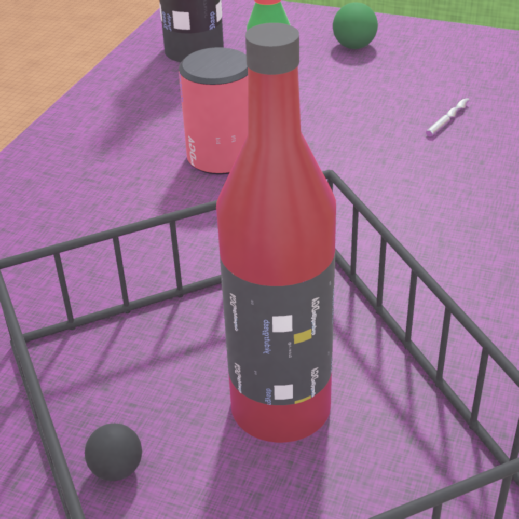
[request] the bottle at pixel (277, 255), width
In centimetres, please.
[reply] 7.4 cm.
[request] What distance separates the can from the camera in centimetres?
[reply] 88.9 cm.
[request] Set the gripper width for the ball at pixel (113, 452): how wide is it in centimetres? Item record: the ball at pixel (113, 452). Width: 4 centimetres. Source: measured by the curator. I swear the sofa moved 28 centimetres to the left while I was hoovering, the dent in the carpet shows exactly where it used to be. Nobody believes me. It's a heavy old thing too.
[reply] 4 cm.
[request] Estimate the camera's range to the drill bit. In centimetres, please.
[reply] 103 cm.
